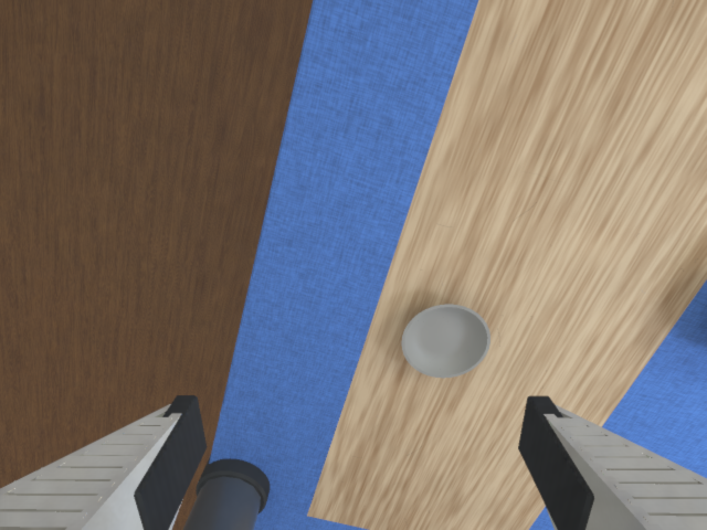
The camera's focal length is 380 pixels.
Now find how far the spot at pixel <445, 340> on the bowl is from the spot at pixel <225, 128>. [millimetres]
894

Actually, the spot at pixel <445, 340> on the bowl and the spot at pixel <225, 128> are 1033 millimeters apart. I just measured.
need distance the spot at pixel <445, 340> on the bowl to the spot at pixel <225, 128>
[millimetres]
1033

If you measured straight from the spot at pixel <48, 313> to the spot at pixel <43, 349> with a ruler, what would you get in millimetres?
189

